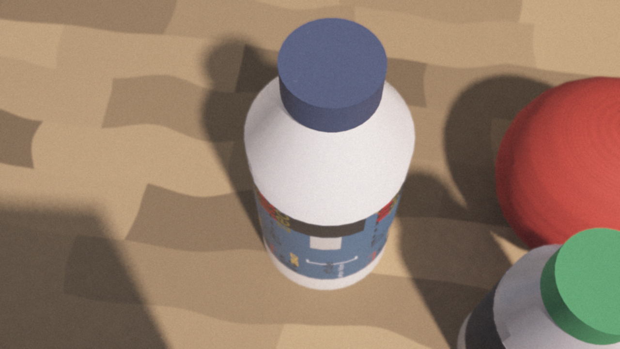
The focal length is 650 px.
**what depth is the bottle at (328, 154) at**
About 18.9 centimeters.

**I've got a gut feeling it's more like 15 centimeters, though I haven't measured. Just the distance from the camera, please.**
About 18.9 centimeters.

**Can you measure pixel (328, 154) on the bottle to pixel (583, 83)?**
About 12 centimeters.

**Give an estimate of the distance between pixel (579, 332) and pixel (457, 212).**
About 12 centimeters.

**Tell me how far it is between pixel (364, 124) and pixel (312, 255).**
About 7 centimeters.

